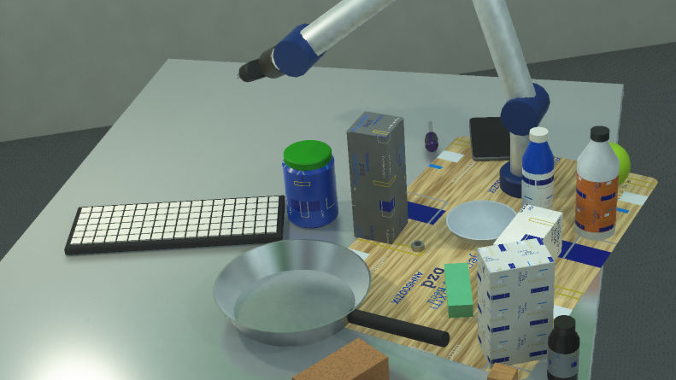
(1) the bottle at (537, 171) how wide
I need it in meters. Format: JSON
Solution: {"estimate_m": 0.05}
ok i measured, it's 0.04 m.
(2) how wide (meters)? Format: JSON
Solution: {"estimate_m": 0.04}
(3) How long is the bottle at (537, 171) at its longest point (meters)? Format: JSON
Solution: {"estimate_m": 0.11}
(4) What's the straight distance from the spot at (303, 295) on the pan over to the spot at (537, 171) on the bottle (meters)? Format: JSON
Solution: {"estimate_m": 0.35}
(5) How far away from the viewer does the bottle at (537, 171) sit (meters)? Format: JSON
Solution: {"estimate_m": 1.6}
